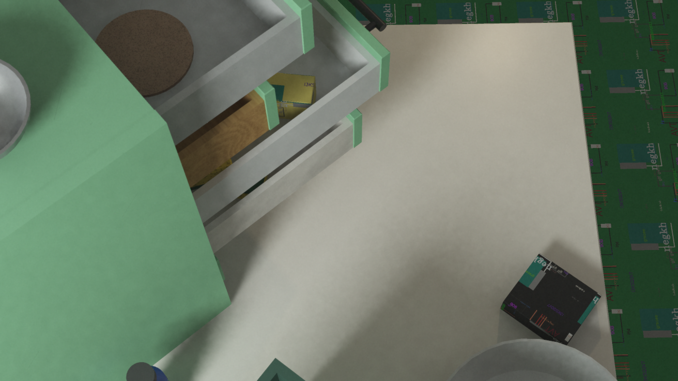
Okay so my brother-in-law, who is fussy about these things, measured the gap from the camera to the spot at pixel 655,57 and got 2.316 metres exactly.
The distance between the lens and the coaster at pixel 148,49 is 0.925 metres.
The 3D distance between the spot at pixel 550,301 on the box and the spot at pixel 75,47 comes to 0.644 metres.
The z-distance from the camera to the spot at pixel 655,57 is 2.316 metres.
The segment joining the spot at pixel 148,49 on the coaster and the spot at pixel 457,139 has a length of 0.516 metres.
